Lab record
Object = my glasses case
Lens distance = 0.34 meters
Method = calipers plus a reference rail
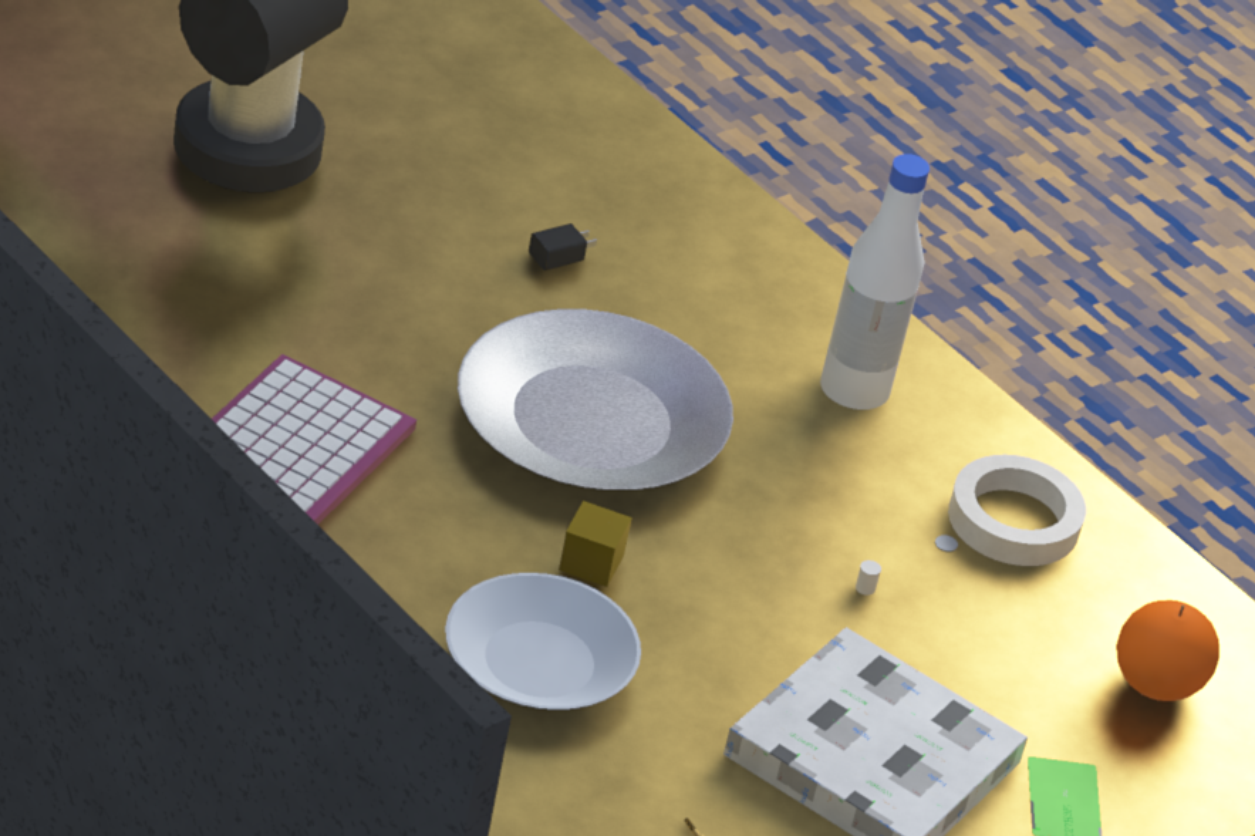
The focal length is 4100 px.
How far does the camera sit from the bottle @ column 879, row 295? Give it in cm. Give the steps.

Real size ≈ 5.8 cm
Opposite edges: (848, 272), (916, 290)
Size in pixels = sqrt((916 - 848)^2 + (290 - 272)^2) = 70 px
Distance = focal length * real size / size in pixels = 4100 * 5.8 / 70 = 339.7 cm
